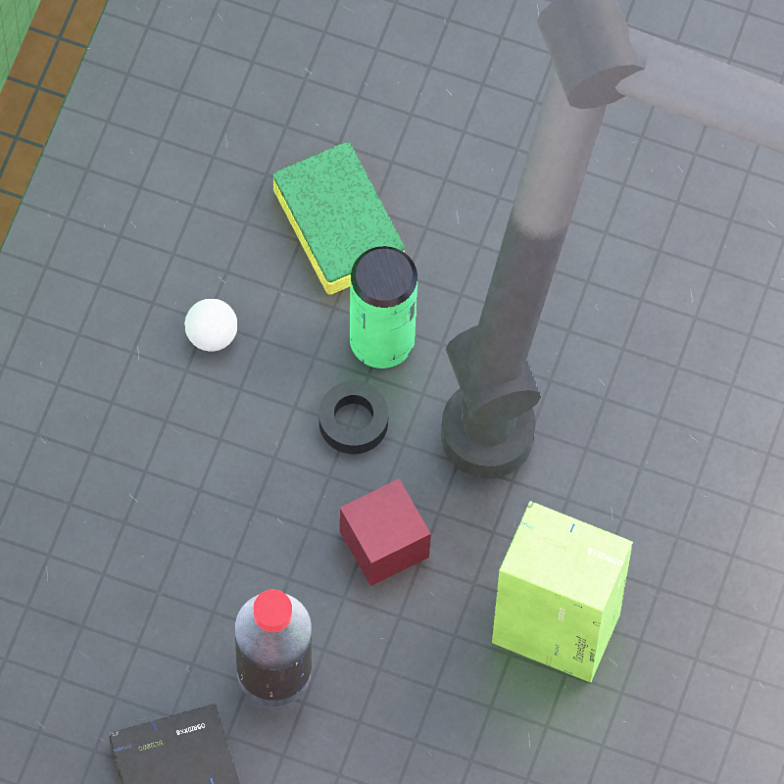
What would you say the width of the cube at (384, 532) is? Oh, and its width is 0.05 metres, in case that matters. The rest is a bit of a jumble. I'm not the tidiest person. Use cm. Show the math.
True size ~ 5.0 cm (your figure)
There's nothing to calculate: the width is 5.0 cm.
